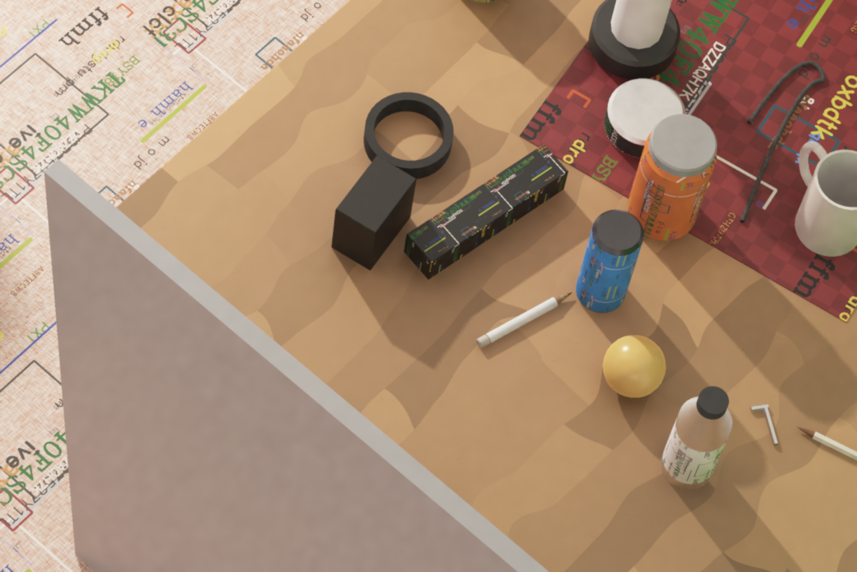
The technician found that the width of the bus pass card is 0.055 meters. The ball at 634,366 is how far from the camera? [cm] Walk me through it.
Real size ≈ 6.2 cm
Opposite edges: (612, 344), (656, 388)
Size in pixels = sqrt((656 - 612)^2 + (388 - 344)^2) = 62 px
Focal length ≈ 2690 px
Depth = focal length * real size / size in pixels = 2690 * 6.2 / 62 = 269.0 cm
